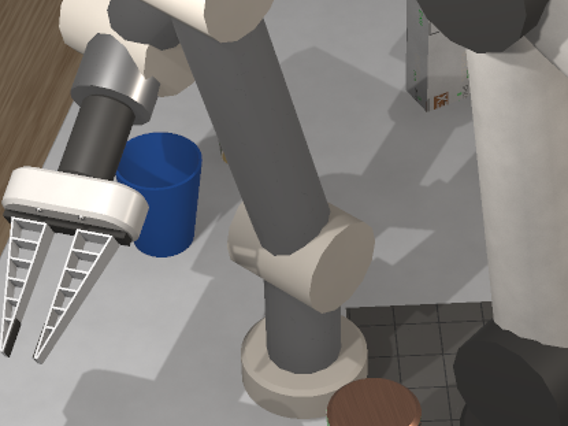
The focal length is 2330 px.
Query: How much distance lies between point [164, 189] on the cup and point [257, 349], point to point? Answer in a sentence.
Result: A straight line from point [164, 189] on the cup to point [257, 349] would be 18 cm long.
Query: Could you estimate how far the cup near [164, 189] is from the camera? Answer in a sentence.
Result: Relative to the camera, the cup near [164, 189] sits at a depth of 205 cm.
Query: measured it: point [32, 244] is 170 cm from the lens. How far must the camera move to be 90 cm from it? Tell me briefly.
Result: Going by the figure you gave, it's 80 cm.
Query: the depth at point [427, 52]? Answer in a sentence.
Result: Relative to the camera, point [427, 52] sits at a depth of 222 cm.
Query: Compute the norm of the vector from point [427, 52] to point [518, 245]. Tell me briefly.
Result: The 3D distance between point [427, 52] and point [518, 245] comes to 51 cm.
